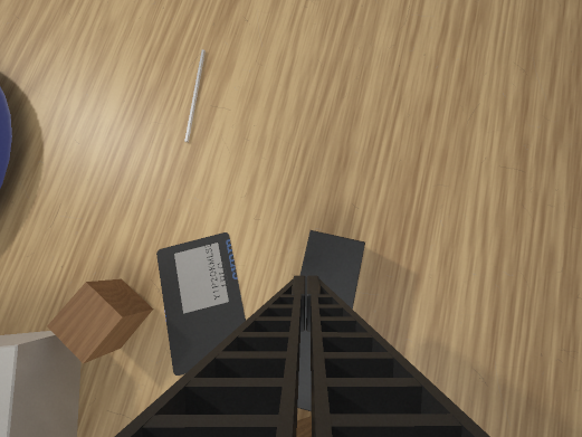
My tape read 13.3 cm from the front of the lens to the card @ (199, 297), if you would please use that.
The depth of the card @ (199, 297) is 13.3 cm.
